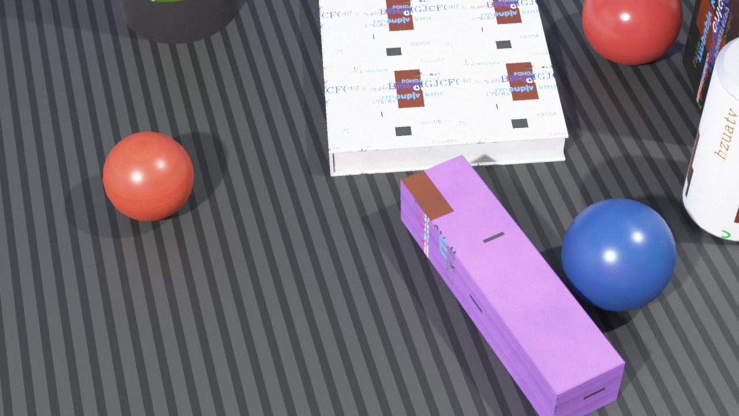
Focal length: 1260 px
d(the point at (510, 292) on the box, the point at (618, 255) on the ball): 6.4 centimetres
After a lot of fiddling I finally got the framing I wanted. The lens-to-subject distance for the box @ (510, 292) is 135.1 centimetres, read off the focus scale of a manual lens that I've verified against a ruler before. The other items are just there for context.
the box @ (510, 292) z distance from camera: 135.1 centimetres
